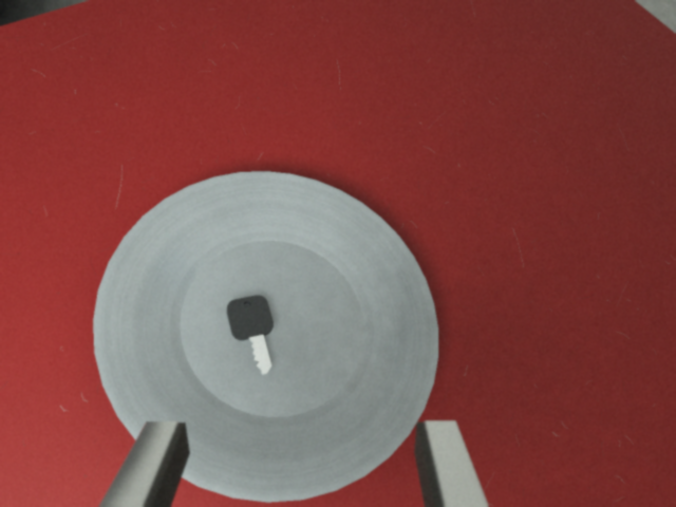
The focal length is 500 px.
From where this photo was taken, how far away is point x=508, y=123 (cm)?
About 42.5 cm
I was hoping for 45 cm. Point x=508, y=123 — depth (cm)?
About 42.5 cm
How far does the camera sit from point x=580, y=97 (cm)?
About 47.1 cm
